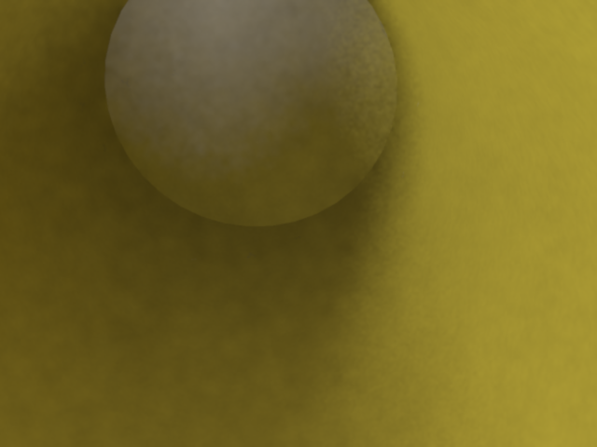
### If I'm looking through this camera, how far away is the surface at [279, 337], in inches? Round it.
~4in

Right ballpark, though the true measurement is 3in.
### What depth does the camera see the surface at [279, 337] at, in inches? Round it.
3in

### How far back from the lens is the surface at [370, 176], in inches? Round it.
~4in

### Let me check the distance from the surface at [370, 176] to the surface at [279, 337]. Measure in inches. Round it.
~1in

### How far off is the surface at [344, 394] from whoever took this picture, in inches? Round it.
~3in

